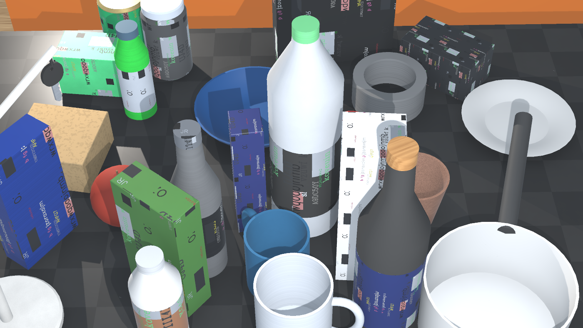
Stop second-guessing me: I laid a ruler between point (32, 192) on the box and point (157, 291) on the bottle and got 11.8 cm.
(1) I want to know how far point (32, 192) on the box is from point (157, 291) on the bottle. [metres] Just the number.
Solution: 0.118
